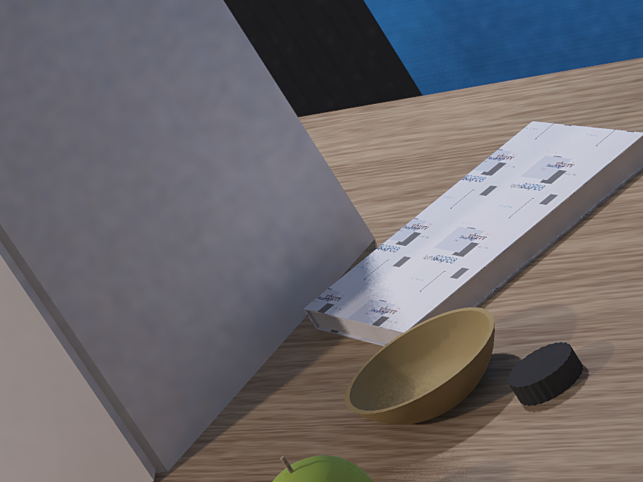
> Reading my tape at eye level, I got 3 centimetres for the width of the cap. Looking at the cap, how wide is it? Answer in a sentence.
The cap has a width of 3 centimetres.
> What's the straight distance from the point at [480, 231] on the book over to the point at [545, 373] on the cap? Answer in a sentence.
The segment joining the point at [480, 231] on the book and the point at [545, 373] on the cap has a length of 18 centimetres.
